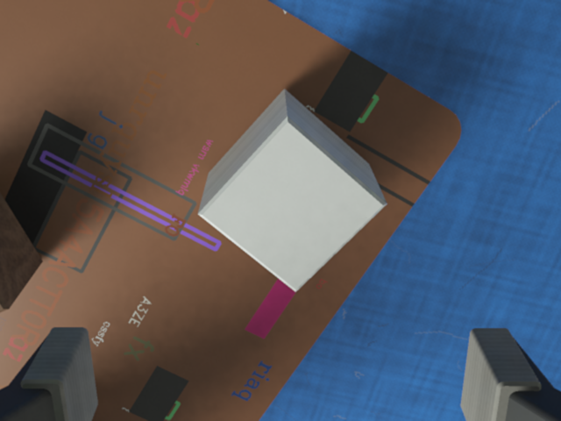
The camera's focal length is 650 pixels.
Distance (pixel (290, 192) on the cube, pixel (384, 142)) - 5.7 centimeters
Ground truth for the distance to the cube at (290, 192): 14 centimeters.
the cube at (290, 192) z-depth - 14 centimeters
